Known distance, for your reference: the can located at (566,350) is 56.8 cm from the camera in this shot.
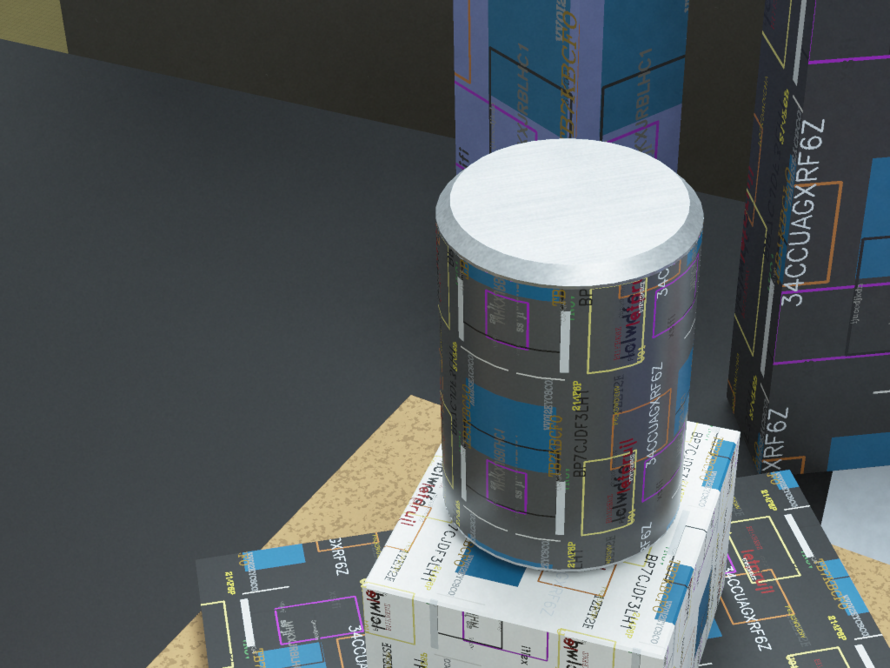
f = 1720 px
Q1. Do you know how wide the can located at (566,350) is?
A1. 8.9 cm

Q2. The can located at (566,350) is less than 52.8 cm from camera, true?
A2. no

